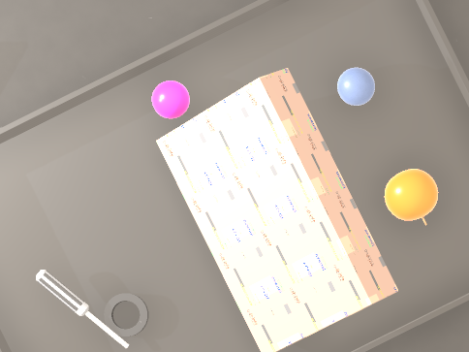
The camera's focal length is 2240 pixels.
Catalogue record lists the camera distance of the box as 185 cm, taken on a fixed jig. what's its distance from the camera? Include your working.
Depth ≈ 185.0 cm (given)
Answer: 185.0 cm
